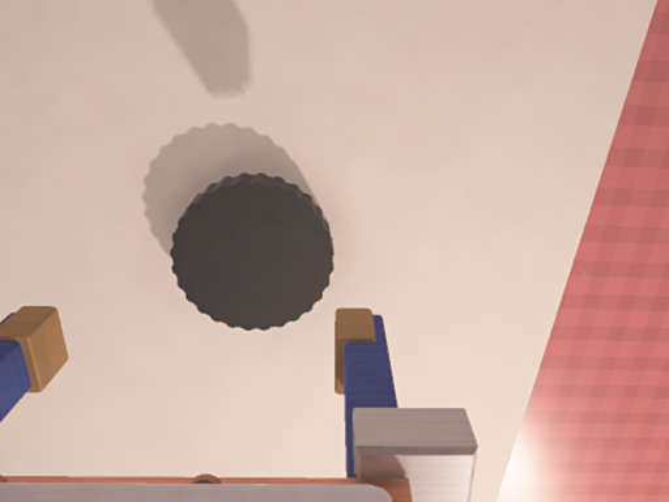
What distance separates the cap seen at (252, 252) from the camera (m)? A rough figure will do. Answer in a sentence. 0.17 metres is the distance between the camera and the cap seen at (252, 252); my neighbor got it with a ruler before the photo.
The distance from the camera to the cap seen at (252, 252) is 0.17 metres.
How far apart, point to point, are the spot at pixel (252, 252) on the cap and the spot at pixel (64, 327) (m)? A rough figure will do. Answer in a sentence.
The straight-line distance between the spot at pixel (252, 252) on the cap and the spot at pixel (64, 327) is 0.08 metres.
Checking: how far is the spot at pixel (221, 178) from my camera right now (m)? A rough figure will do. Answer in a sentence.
The spot at pixel (221, 178) sits 0.17 metres from the camera.
